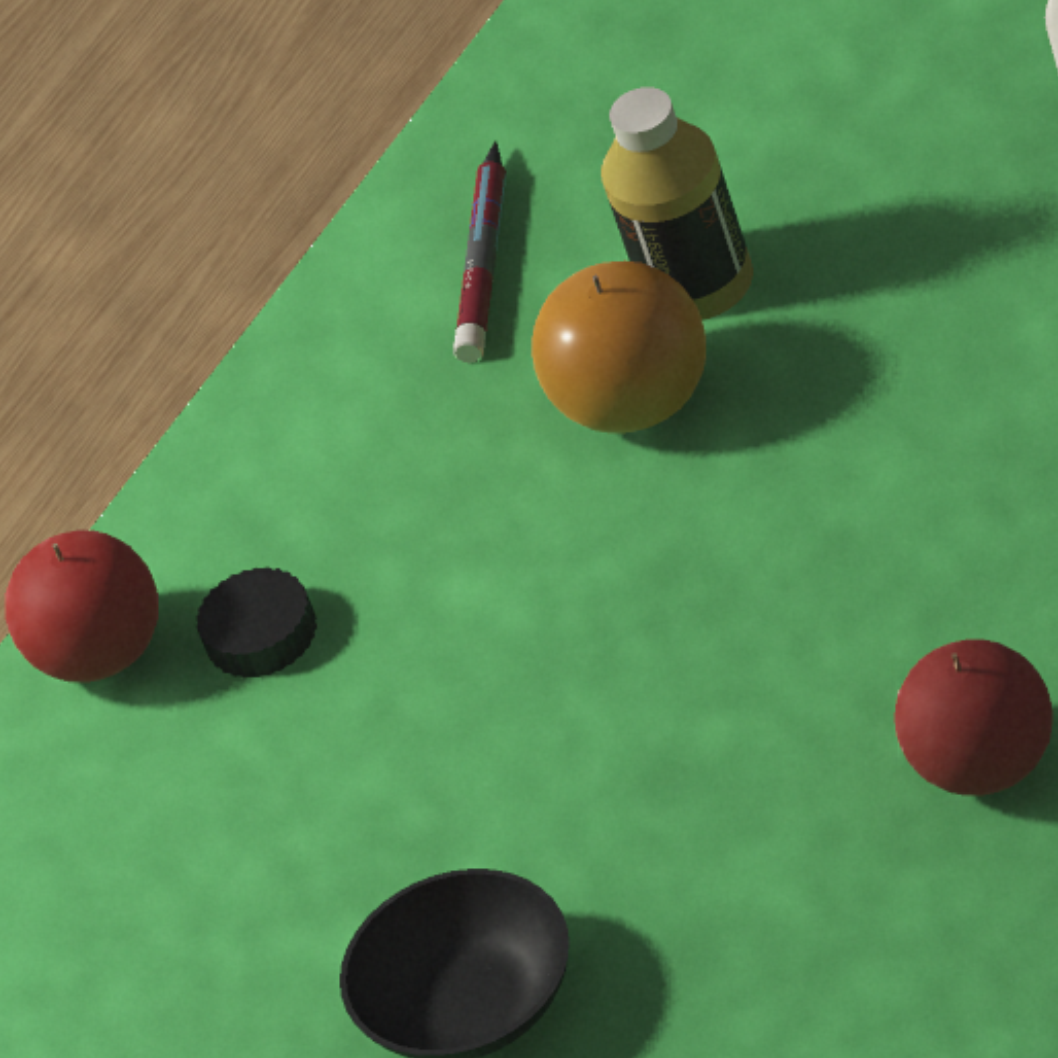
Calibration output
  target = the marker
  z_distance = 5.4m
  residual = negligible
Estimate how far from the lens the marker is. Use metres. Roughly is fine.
5.4m
